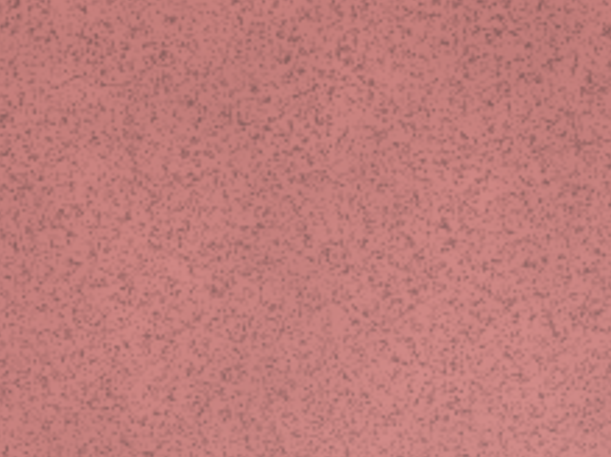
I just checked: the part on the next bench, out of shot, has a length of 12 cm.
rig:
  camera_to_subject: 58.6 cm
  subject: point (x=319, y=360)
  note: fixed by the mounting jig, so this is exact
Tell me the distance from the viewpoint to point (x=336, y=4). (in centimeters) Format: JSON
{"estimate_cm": 53.4}
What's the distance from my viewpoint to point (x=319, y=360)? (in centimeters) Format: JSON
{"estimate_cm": 58.6}
